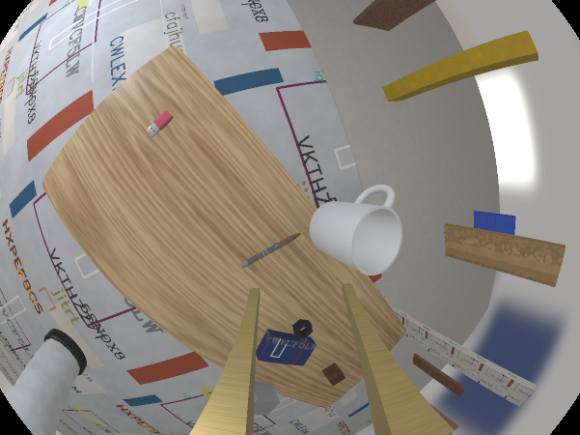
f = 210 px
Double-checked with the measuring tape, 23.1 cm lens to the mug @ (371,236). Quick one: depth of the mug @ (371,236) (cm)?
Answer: 23.1 cm
